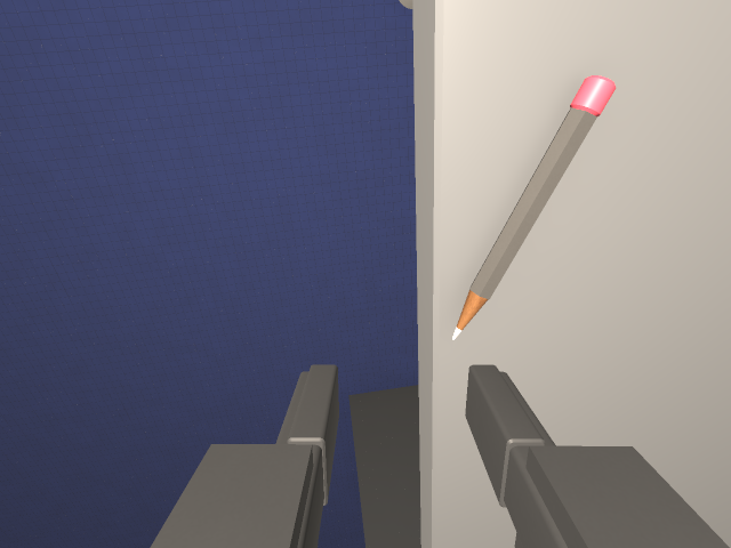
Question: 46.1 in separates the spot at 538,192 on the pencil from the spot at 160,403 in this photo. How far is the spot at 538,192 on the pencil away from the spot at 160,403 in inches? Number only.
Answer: 46.1

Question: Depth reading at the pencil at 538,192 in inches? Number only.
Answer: 3.7

